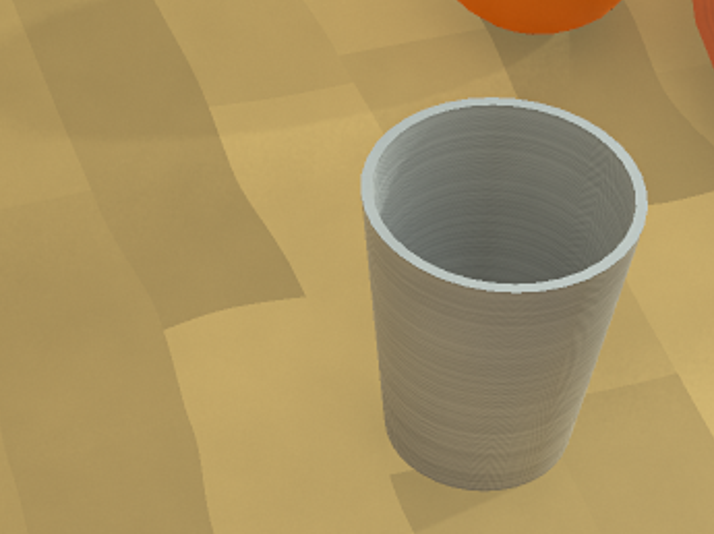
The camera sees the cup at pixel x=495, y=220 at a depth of 0.813 metres.
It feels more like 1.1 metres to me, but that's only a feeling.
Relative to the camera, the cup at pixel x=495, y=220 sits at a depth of 0.813 metres.
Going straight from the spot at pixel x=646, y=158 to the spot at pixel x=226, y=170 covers 0.129 metres.
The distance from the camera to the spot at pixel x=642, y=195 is 0.768 metres.
